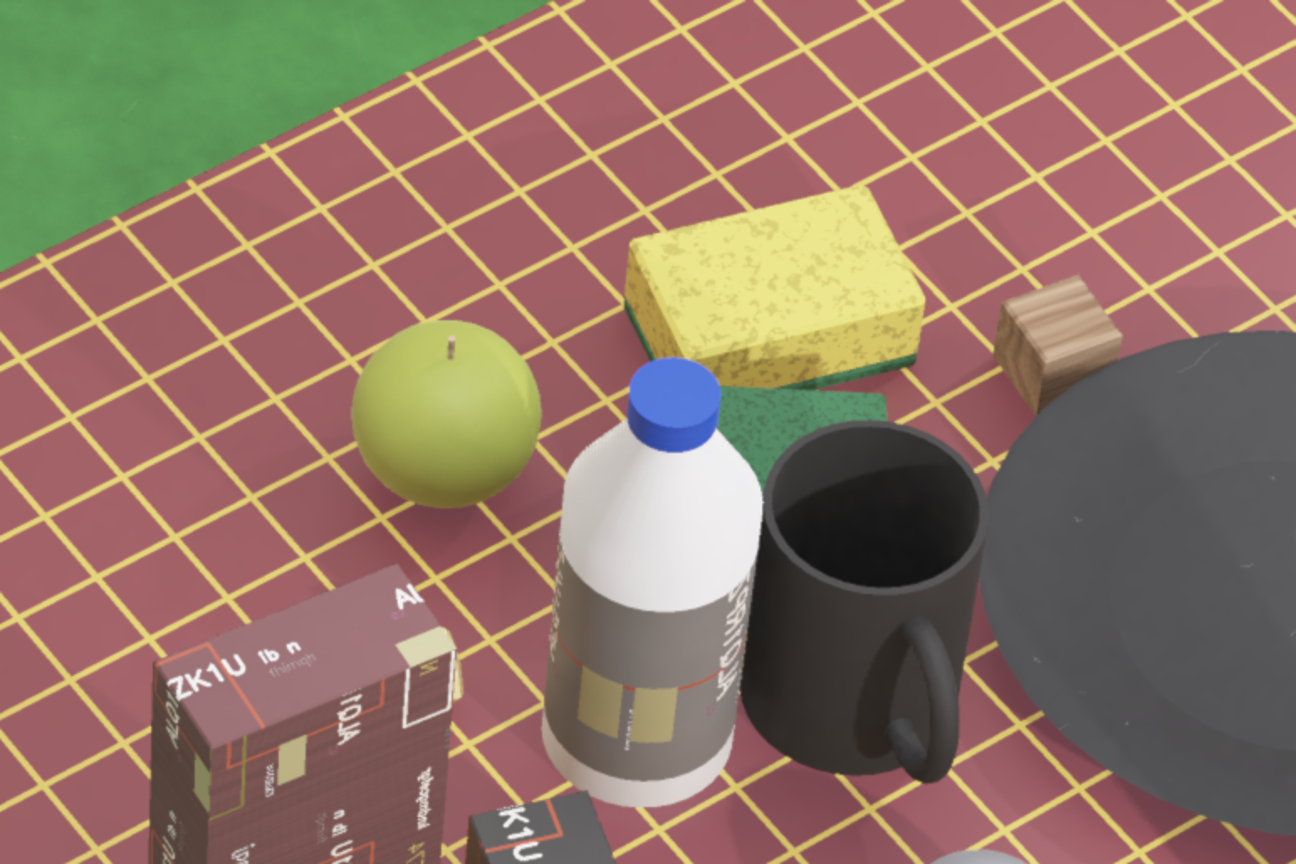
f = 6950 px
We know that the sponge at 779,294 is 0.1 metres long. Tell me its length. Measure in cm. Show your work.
True span: about 10.0 cm (given)
No estimate is needed, so the answer is 10.0 cm.
